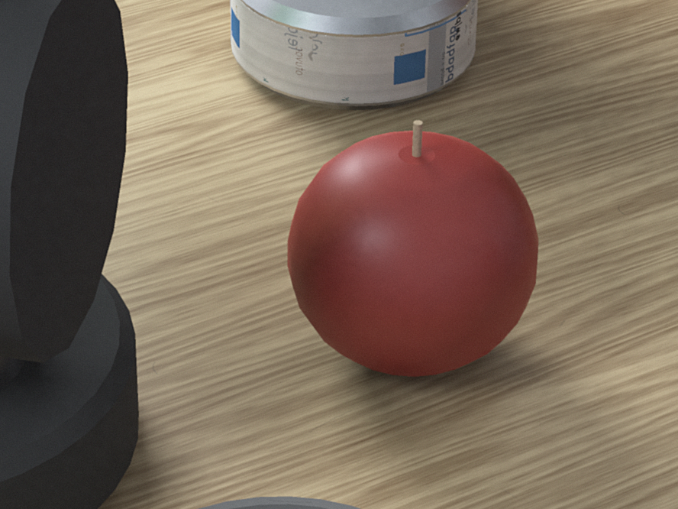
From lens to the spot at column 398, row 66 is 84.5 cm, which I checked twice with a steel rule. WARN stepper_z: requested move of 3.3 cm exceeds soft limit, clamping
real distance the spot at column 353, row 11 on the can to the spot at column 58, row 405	24.9 cm
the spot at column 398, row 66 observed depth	84.5 cm
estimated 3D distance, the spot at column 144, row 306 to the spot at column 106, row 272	2.4 cm
